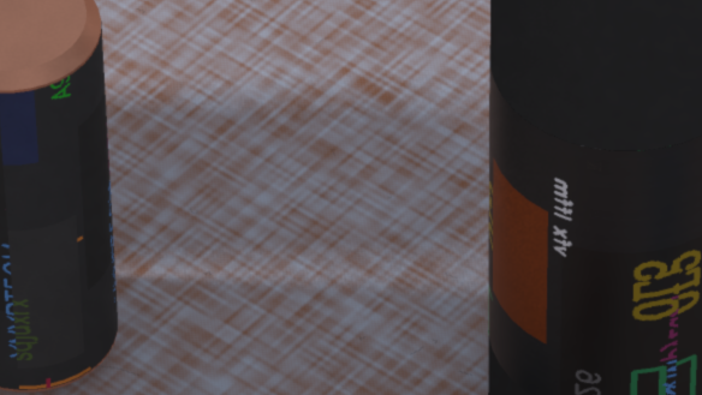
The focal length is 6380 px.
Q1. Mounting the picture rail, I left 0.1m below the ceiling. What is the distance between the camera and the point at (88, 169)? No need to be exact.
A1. 1.9m

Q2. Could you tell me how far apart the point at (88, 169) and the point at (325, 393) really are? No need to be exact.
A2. 0.1m

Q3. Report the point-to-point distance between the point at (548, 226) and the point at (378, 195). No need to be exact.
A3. 0.2m

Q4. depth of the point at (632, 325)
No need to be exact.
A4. 1.8m

